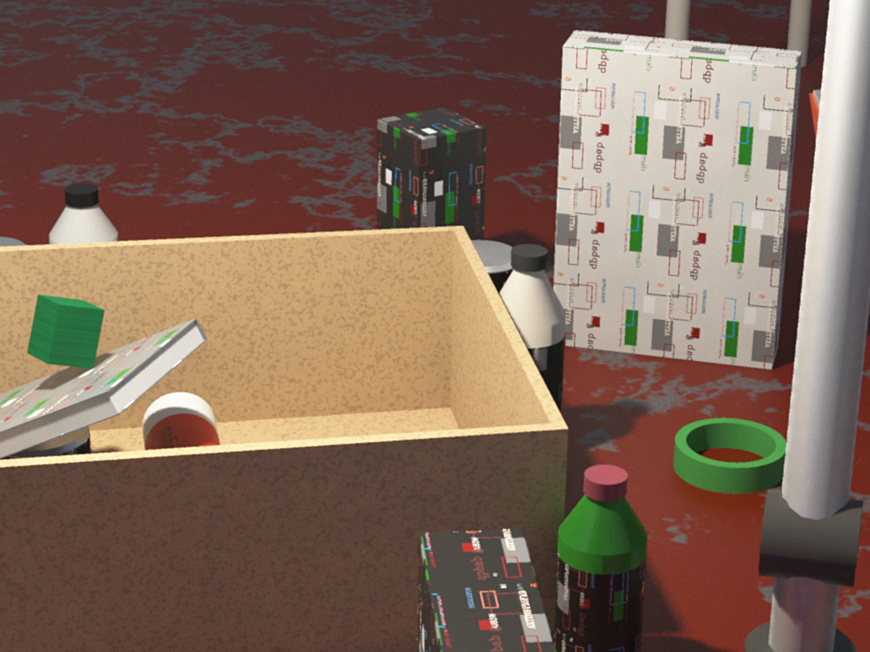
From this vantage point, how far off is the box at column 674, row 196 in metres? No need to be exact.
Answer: It's 2 m away.
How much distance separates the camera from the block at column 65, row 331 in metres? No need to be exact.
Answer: About 1.7 m.
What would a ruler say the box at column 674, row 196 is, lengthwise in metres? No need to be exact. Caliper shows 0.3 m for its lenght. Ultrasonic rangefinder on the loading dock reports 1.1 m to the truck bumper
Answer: It's 0.3 m, as stated.
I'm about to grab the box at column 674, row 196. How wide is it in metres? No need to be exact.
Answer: 0.2 m wide.
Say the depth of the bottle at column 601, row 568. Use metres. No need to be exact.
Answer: 1.5 m.
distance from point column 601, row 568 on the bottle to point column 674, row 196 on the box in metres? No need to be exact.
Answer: 0.6 m
